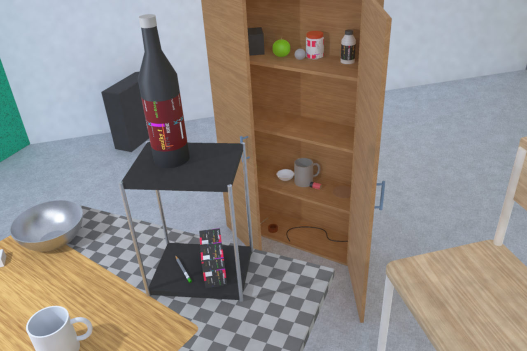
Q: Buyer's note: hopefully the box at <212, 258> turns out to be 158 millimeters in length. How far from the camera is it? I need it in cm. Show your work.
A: Actual size ≈ 13.6 cm
Opposite edges: (208, 229), (216, 286)
Size in the image = √((216 − 208)² + (286 − 229)²) = 58 px
Focal length ≈ 490 px
Depth = focal length × actual size ÷ size in the image = 490 × 13.6 ÷ 58 = 114.9 cm
